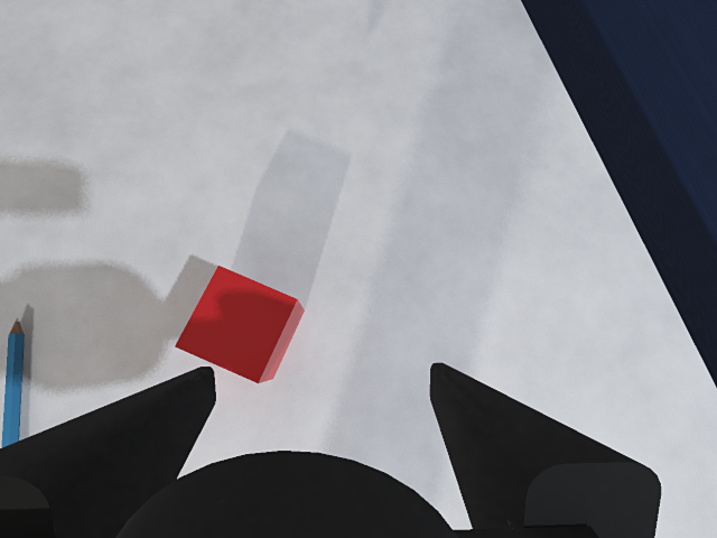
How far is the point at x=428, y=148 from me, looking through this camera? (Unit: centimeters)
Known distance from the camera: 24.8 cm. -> 24.8 cm
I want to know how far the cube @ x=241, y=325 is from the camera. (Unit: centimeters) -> approximately 17.2 cm
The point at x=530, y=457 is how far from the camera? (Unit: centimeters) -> approximately 5.8 cm
